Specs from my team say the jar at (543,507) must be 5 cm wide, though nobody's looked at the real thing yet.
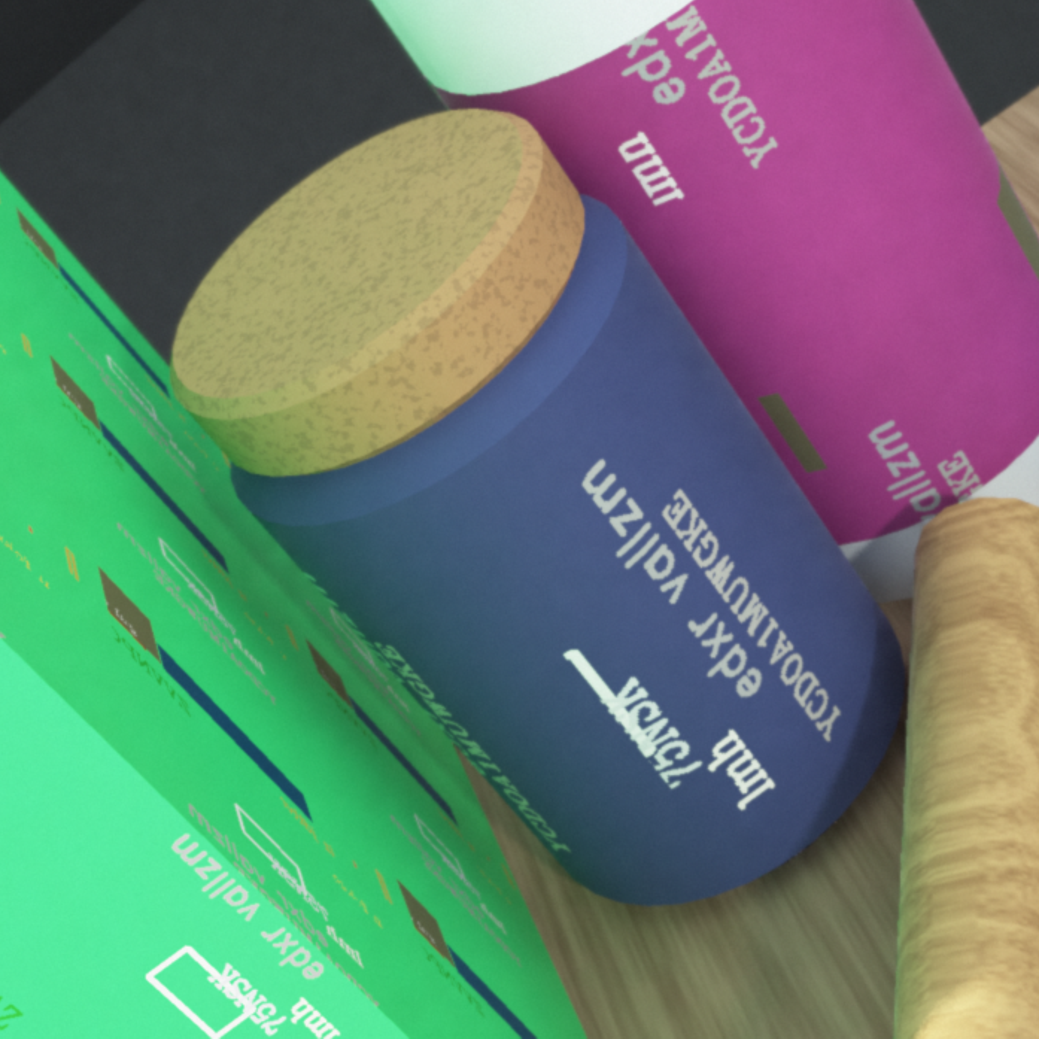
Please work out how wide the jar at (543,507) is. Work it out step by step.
Depth ≈ 30.7 cm
Edge pixels: (384, 662), (719, 369)
Span in the image = √((719 − 384)² + (662 − 369)²) = 445 px
Focal length ≈ 2130 px
Real span = depth × span in the image ÷ focal length = 30.7 × 445 ÷ 2130 = 6.4 cm
